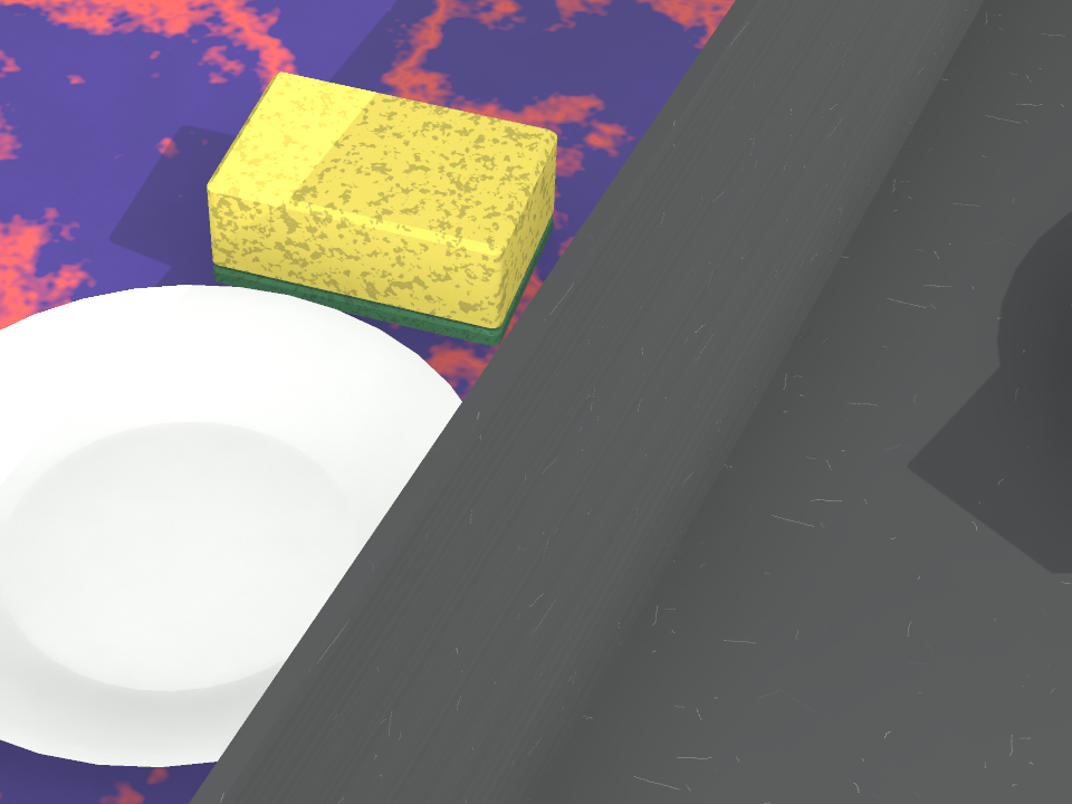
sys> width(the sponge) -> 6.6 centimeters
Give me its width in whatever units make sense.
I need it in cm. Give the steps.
Real span ≈ 6.6 cm, as given
Answer: 6.6 cm
